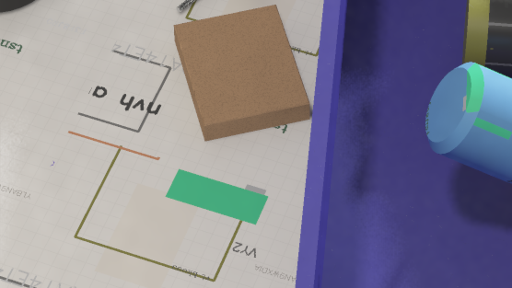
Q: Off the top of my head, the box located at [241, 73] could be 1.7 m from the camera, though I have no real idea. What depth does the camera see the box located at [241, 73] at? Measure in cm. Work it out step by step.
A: Actual size ~ 8.1 cm
Endpoints: (187, 83), (294, 61)
Size in the image = sqrt((294 - 187)**2 + (83 - 61)**2) = 109 px
Focal length ~ 2180 px
Distance = focal length * actual size / size in the image = 2180 * 8.1 / 109 = 162.0 cm
